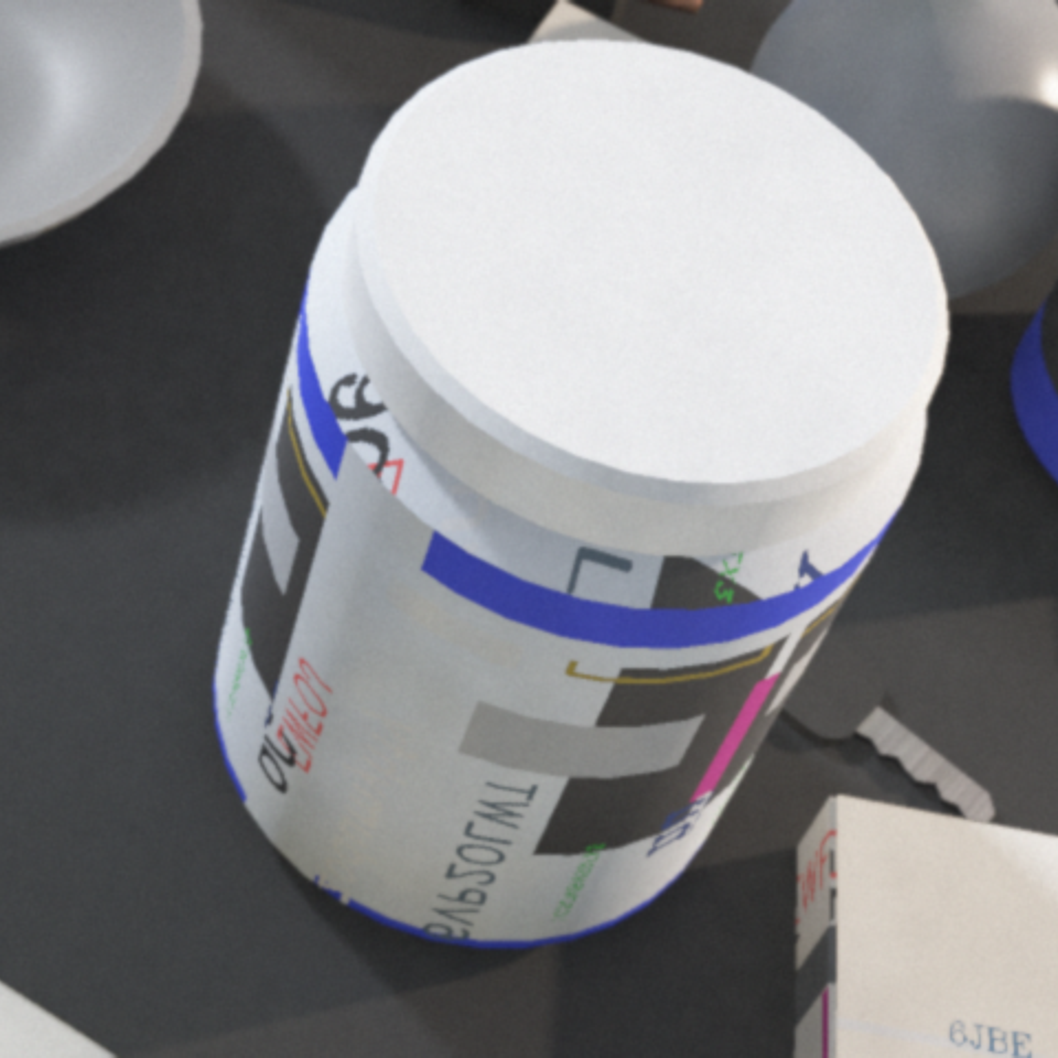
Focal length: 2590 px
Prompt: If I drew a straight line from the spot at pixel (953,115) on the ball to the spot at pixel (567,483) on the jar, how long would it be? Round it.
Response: 18 cm

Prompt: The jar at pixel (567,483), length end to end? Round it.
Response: 14 cm

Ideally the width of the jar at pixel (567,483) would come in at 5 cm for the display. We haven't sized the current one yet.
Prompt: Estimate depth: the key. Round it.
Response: 45 cm

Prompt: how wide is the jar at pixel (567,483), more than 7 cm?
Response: Yes

